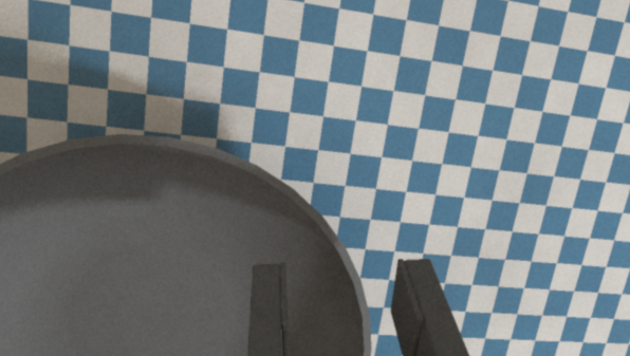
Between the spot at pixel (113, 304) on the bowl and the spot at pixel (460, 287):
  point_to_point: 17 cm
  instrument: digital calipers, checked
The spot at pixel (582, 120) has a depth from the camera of 24.1 cm.
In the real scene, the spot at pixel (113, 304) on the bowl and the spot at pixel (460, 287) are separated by 17 cm, point to point.
